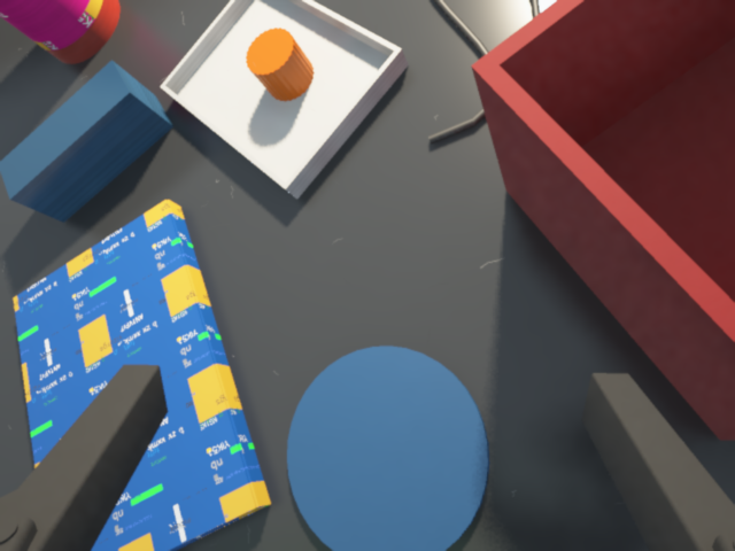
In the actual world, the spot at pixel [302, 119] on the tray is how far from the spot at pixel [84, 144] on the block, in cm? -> 12.8 cm
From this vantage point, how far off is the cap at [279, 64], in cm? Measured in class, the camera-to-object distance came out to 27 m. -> That 27 m doesn't fit this picture. I'd estimate 27.4 cm.
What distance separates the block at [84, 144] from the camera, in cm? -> 30.5 cm
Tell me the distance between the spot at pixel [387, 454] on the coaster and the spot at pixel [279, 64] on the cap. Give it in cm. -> 19.7 cm
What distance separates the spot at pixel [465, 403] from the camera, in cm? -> 21.7 cm
